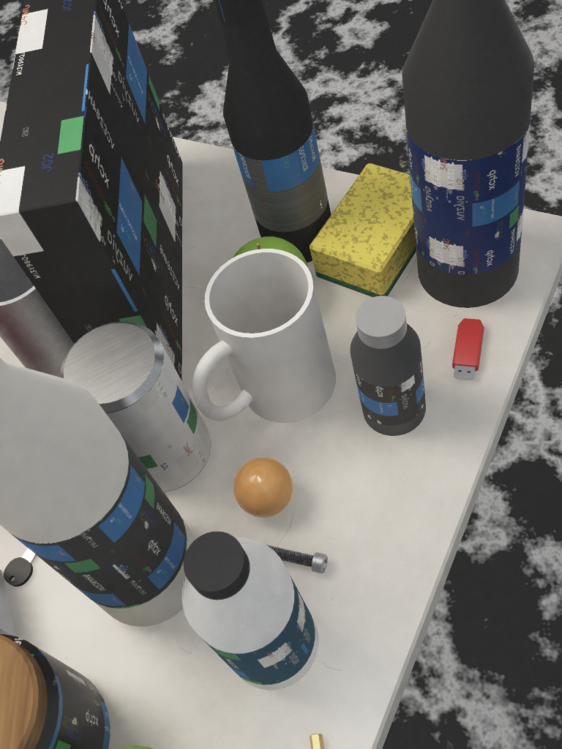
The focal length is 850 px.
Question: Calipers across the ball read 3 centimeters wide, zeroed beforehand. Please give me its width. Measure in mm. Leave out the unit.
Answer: 30

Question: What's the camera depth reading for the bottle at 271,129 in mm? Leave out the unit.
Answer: 442

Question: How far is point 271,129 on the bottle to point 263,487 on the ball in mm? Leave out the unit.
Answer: 185

